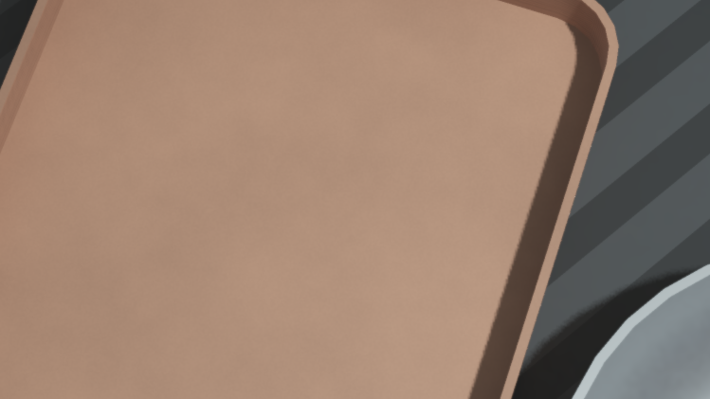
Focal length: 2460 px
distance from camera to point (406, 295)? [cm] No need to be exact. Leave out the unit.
79

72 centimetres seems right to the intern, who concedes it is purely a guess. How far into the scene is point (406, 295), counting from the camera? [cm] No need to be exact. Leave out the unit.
79

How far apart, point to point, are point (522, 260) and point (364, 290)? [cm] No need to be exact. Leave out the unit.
5

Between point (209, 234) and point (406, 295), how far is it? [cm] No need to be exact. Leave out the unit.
7

